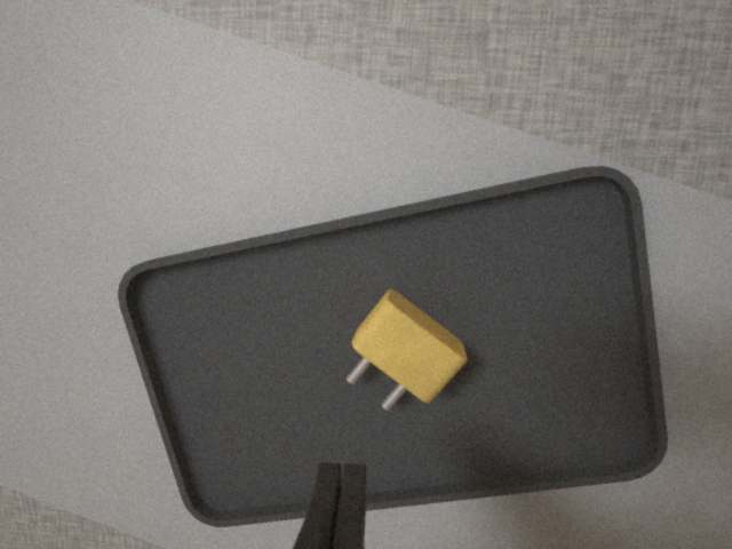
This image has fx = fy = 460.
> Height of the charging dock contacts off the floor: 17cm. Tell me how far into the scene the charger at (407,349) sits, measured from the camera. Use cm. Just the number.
17.9
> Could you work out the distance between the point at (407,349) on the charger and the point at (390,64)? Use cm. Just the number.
11.5
